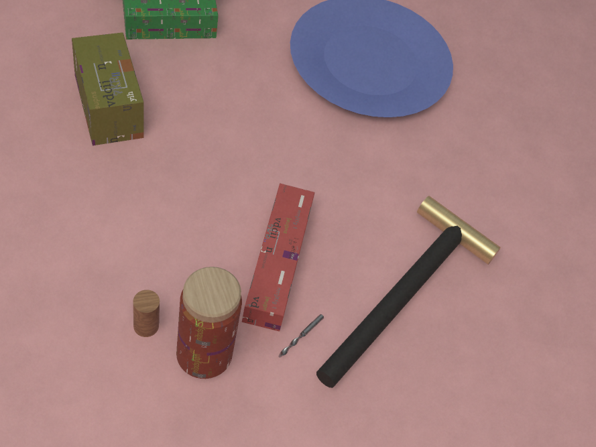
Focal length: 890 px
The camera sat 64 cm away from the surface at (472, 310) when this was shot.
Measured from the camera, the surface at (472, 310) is 64 cm away.
